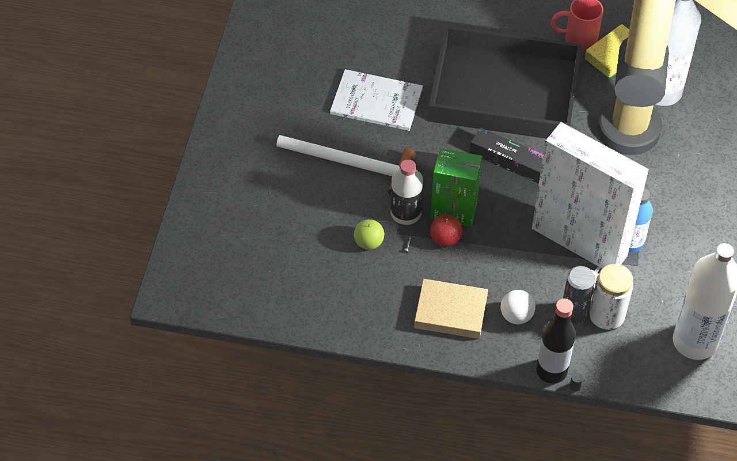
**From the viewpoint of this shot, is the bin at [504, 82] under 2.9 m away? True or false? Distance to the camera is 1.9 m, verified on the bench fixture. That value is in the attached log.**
true

